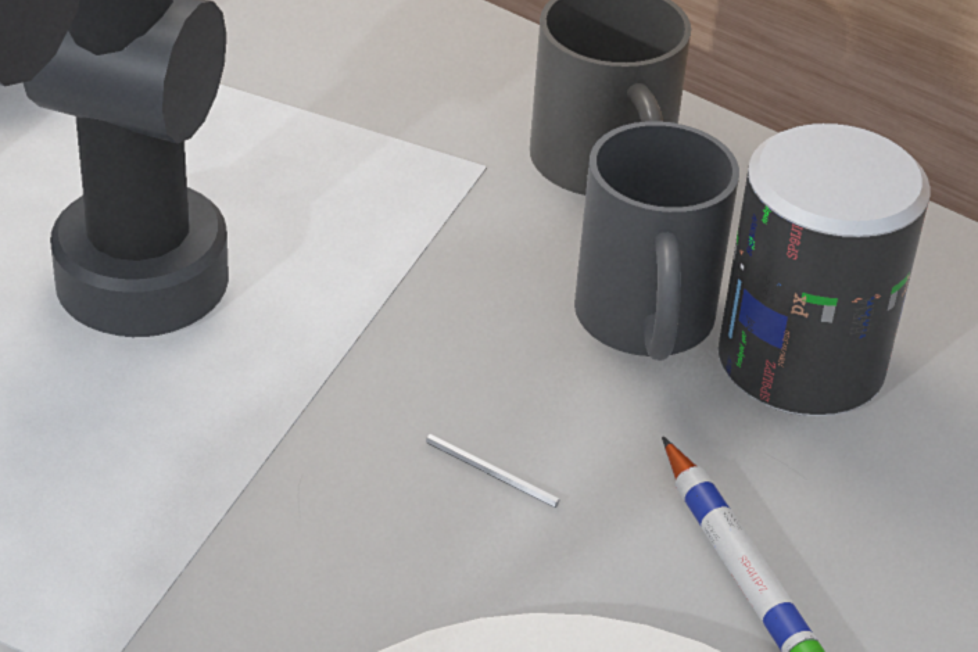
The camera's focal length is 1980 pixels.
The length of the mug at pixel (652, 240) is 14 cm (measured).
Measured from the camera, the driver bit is 110.5 cm away.
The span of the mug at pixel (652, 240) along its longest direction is 14 cm.
